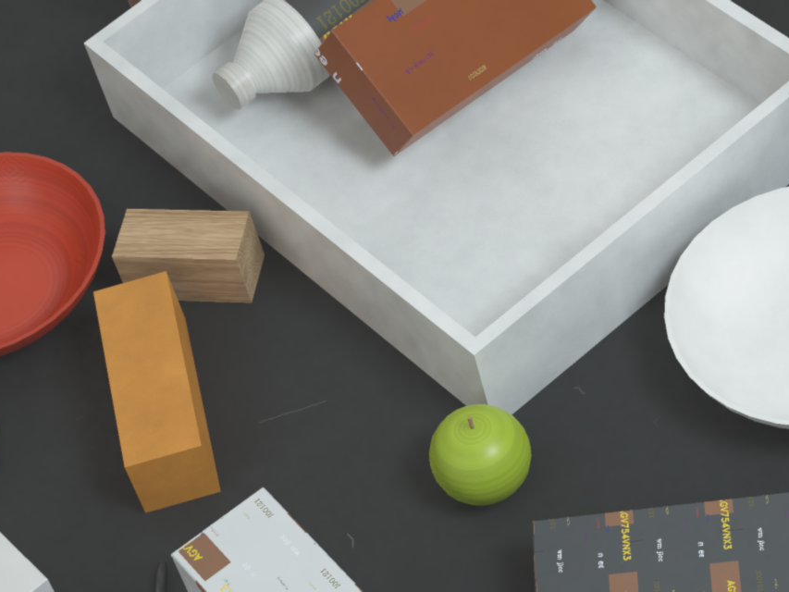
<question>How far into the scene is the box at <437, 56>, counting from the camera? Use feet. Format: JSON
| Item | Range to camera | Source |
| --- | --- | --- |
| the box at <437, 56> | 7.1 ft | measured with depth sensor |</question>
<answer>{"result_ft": 7.1}</answer>
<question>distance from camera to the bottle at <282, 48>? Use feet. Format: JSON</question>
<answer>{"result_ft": 7.3}</answer>
